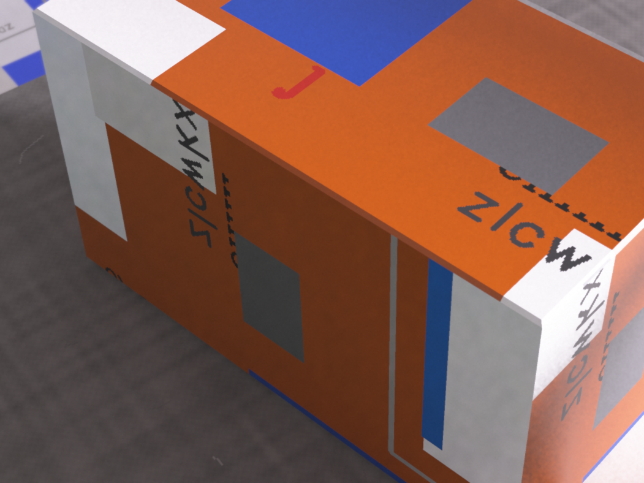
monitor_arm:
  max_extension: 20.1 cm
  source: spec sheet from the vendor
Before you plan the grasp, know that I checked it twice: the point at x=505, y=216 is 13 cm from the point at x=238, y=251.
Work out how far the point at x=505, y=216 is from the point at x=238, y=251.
The distance from the point at x=505, y=216 to the point at x=238, y=251 is 13 cm.
